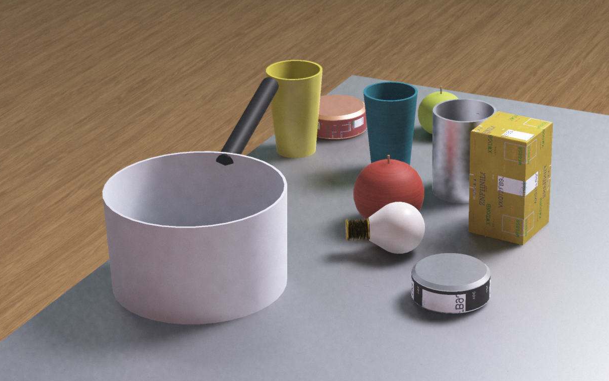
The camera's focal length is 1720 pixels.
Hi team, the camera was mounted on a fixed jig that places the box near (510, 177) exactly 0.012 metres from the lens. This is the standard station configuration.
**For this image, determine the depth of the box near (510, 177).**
Roughly 1.95 metres. The 0.012 metres figure must have the wrong number or unit.

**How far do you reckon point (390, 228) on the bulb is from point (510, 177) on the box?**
0.15 metres

